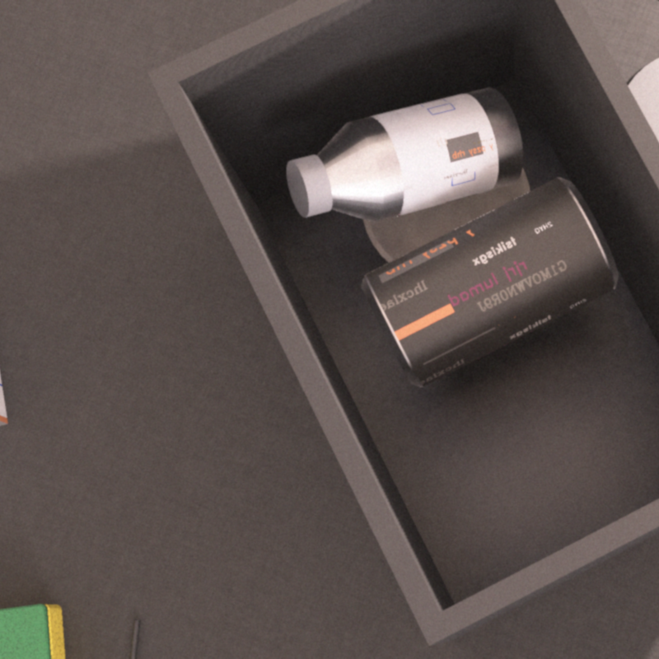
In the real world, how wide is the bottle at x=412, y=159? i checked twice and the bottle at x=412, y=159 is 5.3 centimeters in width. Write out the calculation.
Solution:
Physical size ~ 5.3 cm (as stated)
Answer: 5.3 cm
